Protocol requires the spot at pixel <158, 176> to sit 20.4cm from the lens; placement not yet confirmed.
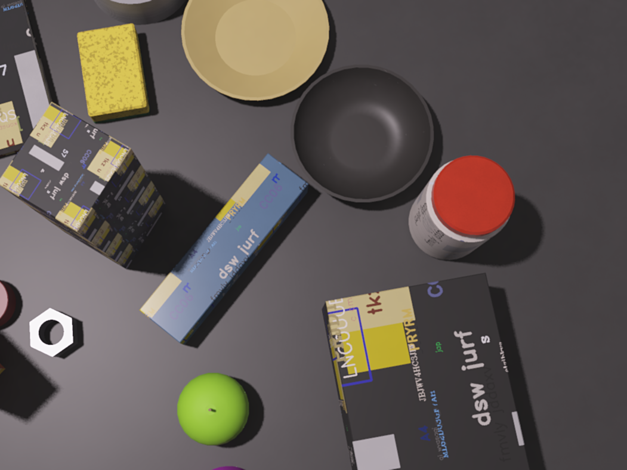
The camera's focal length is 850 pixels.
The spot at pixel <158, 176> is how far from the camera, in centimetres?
82.5cm

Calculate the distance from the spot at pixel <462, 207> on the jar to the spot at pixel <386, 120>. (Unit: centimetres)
17.3cm

